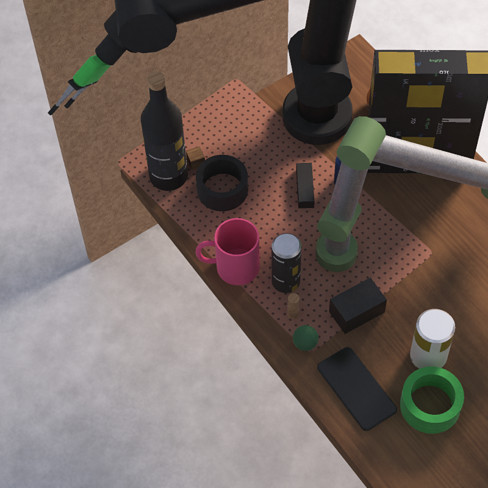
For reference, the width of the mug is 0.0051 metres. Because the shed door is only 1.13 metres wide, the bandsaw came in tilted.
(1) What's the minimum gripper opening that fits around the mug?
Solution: 0.0051 metres can't be right. It looks like about 0.11 metres.
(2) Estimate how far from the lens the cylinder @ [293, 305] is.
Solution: Around 2.21 metres.
